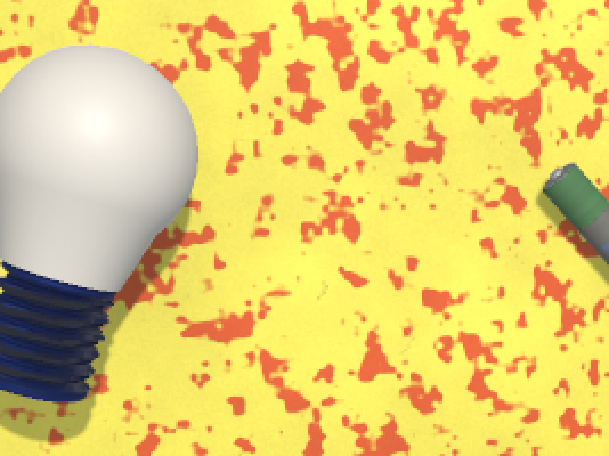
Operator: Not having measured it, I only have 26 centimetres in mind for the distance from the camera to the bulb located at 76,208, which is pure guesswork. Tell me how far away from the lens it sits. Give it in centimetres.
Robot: 19 centimetres
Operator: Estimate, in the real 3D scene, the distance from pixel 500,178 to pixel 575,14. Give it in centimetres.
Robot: 5 centimetres
